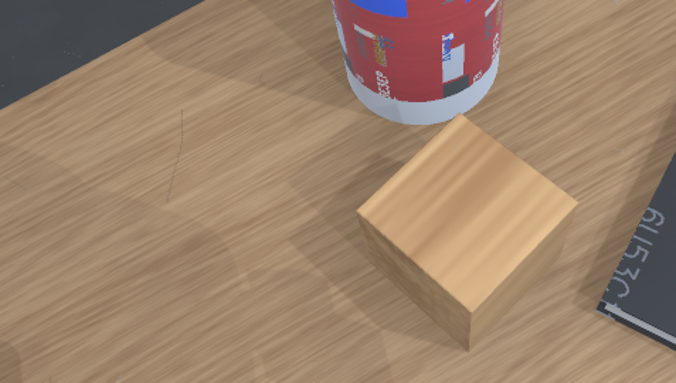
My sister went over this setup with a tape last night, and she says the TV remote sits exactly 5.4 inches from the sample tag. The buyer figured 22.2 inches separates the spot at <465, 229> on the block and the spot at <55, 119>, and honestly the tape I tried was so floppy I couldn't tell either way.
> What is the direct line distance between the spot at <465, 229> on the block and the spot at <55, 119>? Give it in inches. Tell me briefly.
approx 6.6 inches
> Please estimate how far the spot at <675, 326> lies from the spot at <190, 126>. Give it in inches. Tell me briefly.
My estimate is 6.7 inches.
